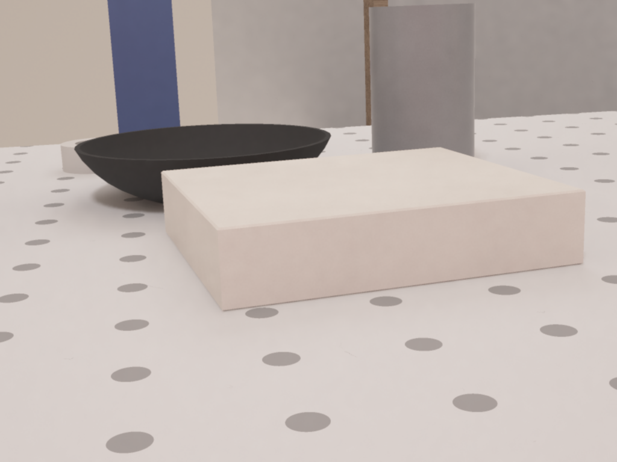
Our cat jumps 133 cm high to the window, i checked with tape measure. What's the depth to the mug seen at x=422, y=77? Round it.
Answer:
54 cm
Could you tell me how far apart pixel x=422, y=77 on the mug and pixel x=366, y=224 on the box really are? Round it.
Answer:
22 cm
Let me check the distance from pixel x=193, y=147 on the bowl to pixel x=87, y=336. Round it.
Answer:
31 cm
